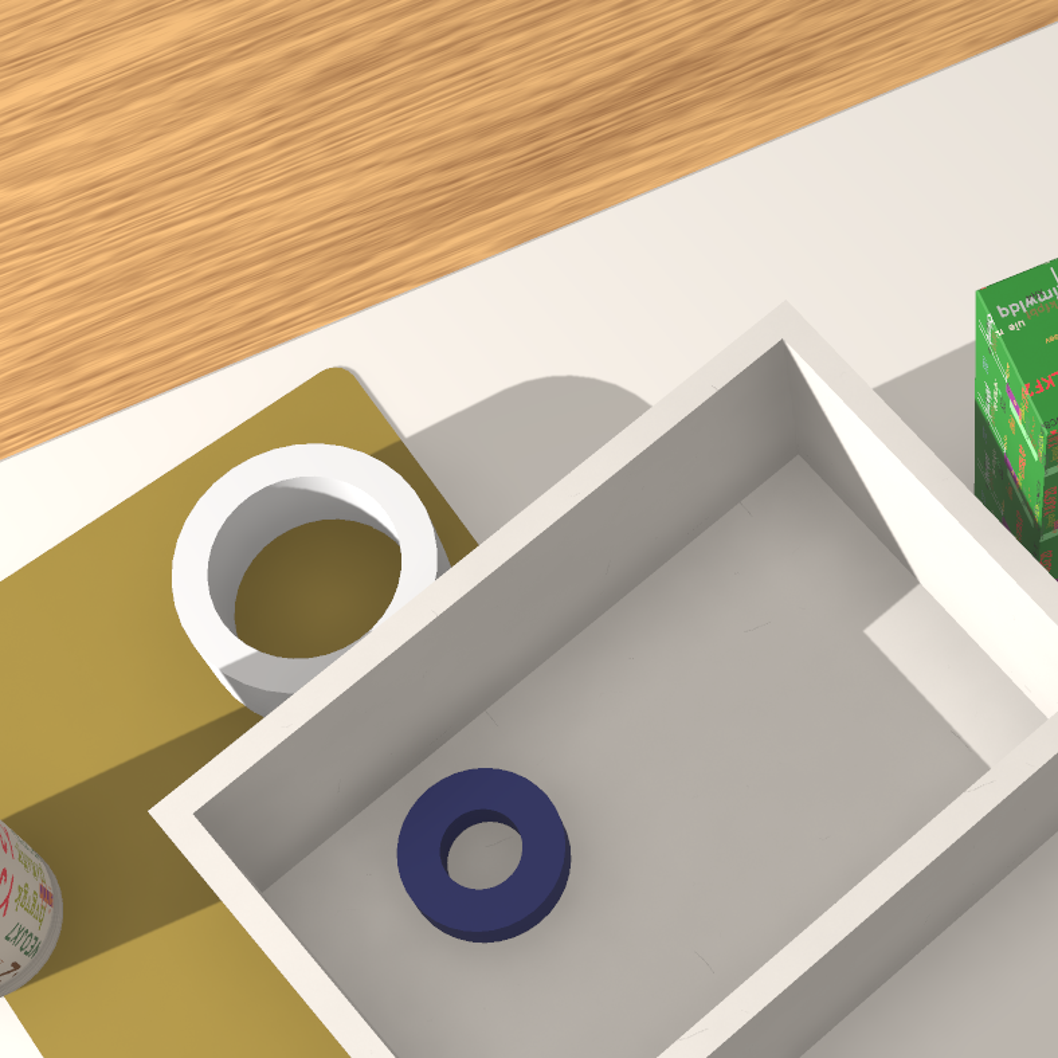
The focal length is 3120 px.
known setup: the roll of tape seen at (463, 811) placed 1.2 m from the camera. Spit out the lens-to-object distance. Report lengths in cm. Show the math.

Depth = 120.0 cm (your figure)
Answer: 120.0 cm
